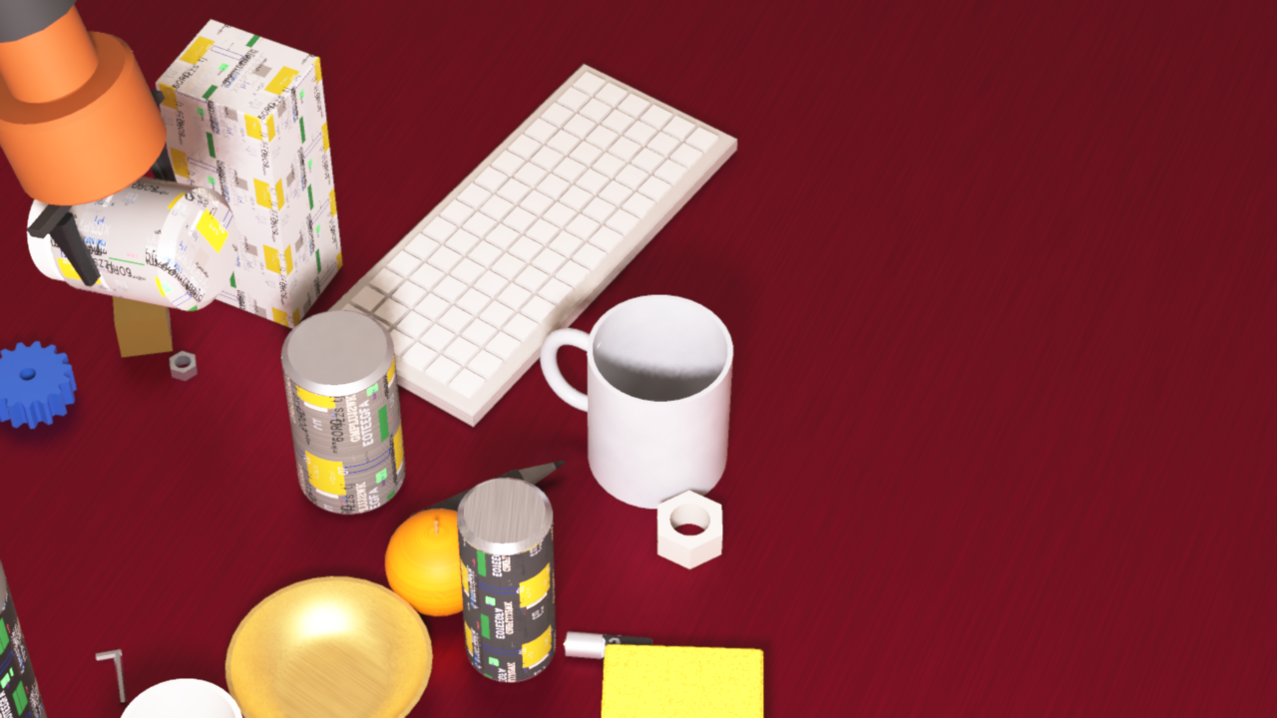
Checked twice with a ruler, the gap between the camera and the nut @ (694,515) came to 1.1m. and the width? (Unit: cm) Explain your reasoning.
Depth = 110.0 cm, as given
Opposite edges: (657, 530), (721, 530)
Apparent size = 721 - 657 = 64 px
Focal length: about 2640 px
True size = depth * apparent size / focal length = 110.0 * 64 / 2640 = 2.7 cm
